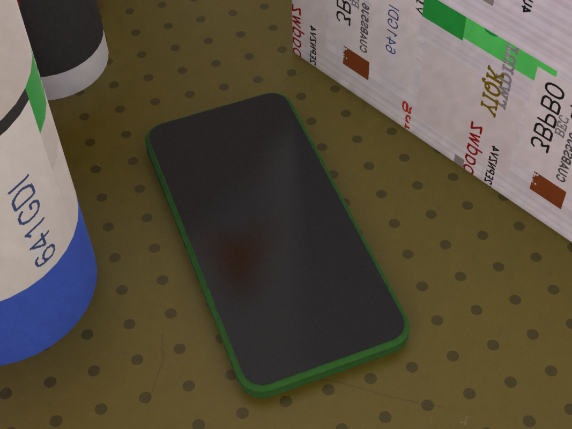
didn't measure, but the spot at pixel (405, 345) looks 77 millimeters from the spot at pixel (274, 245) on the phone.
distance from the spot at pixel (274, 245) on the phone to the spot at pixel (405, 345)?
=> From the spot at pixel (274, 245) on the phone to the spot at pixel (405, 345) it is 65 millimeters.
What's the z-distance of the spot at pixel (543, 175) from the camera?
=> The depth of the spot at pixel (543, 175) is 386 millimeters.
